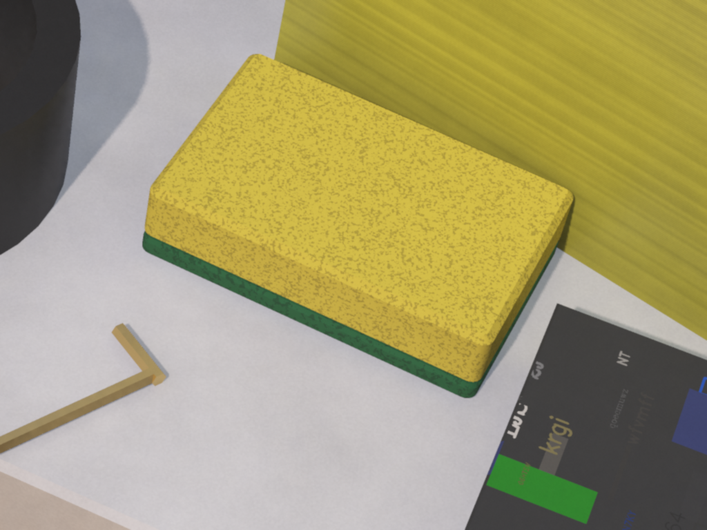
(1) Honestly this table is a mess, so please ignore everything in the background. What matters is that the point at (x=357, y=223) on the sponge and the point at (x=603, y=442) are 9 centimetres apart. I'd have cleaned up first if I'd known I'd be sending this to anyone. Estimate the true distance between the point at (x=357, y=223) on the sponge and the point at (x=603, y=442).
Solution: 9 centimetres.
